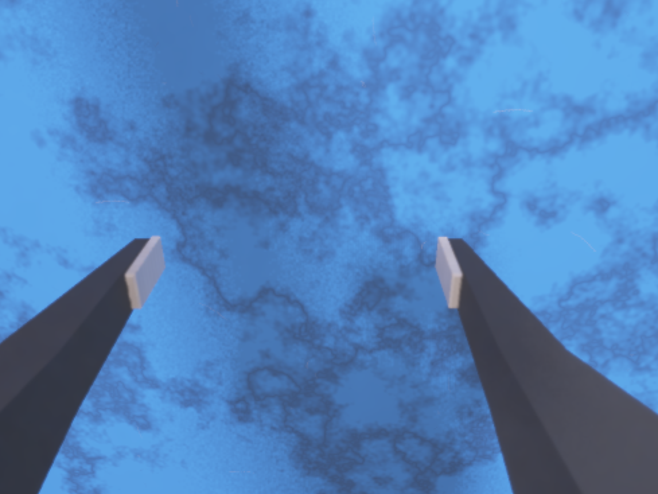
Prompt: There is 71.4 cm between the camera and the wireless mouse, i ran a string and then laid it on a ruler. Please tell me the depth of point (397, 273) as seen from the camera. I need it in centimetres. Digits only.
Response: 22.2

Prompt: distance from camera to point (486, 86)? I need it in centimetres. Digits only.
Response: 18.4

